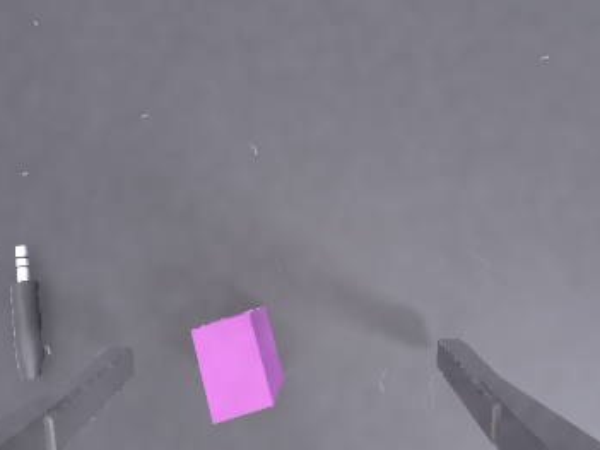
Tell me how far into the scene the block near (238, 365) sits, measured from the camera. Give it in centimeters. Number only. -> 9.9
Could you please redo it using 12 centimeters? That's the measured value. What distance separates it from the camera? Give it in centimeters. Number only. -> 12
